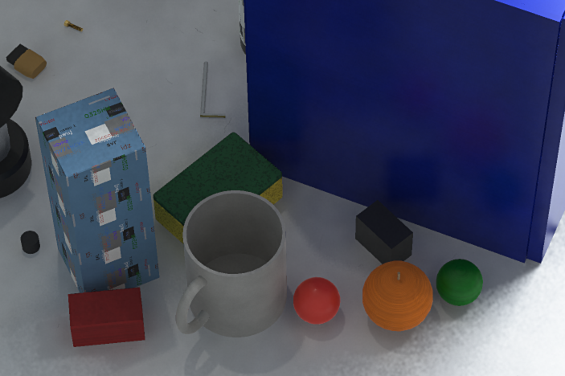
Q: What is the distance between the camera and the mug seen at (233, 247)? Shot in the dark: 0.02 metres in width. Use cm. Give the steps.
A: Physical size ≈ 9.1 cm
Opposite edges: (185, 260), (286, 267)
Size in the image = √((286 - 185)² + (267 - 260)²) = 101 px
Focal length ≈ 2330 px
Distance from the camera = focal length · physical size / size in the image = 2330 · 9.1 / 101 = 209.9 cm
